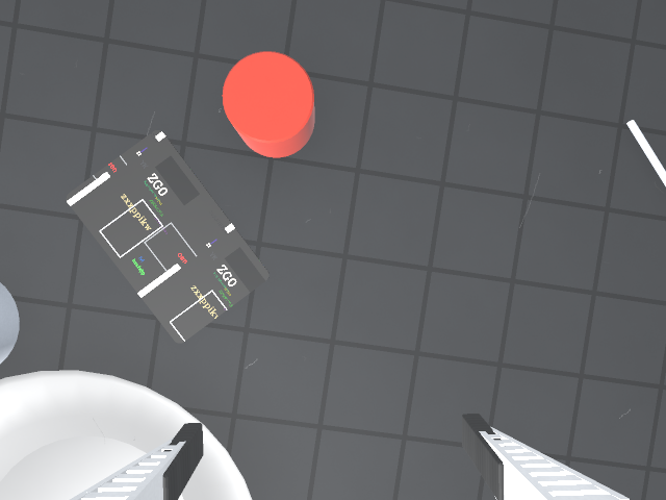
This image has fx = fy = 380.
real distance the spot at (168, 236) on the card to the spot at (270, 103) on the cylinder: 8 centimetres
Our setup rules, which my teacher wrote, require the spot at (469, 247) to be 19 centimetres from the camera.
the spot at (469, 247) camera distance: 18 centimetres
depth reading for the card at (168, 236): 18 centimetres
